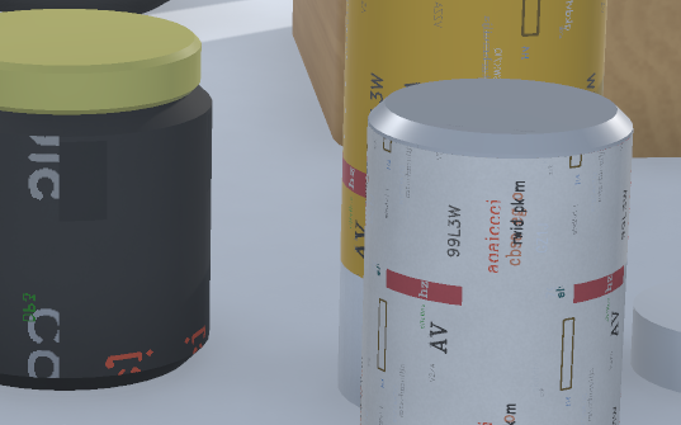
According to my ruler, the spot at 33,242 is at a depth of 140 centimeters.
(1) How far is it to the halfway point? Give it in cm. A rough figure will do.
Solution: 70
